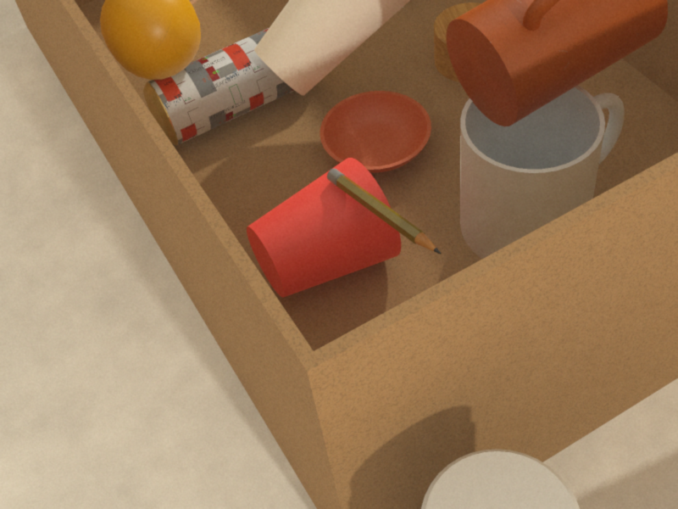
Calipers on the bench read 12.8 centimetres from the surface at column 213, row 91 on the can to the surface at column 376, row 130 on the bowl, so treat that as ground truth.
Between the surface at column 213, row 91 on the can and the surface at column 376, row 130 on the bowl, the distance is 12.8 centimetres.
